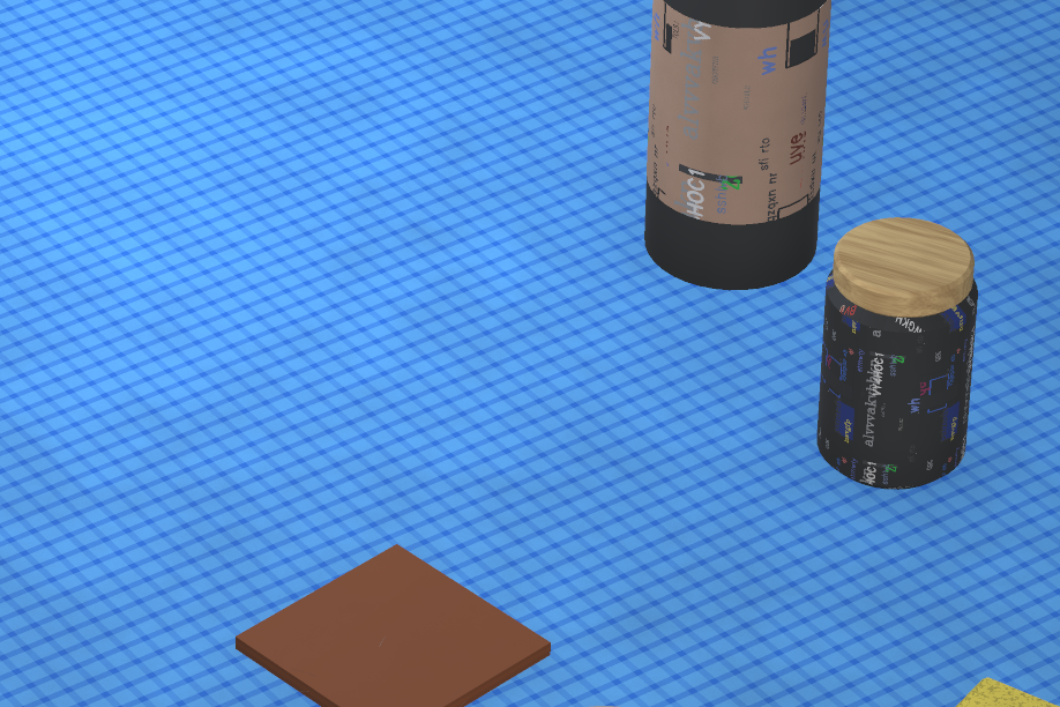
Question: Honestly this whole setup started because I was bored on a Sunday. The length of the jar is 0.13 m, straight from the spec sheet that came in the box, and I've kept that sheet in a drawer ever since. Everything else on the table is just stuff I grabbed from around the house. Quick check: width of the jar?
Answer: 0.07 m

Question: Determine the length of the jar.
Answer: 0.13 m.

